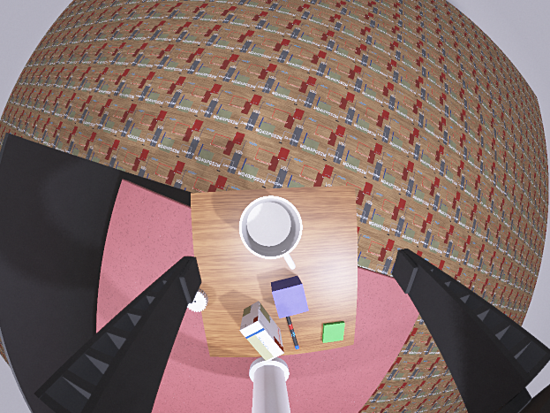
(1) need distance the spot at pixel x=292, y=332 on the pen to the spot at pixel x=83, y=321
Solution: Roughly 66.6 cm in a straight line.
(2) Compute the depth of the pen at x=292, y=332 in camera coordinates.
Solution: The camera is 40.6 cm from the pen at x=292, y=332.
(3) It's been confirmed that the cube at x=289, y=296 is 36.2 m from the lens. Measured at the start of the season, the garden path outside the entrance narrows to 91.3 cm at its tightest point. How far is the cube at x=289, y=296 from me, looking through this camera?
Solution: It looks closer to 36.2 cm, so I'd double-check that 36.2 m.
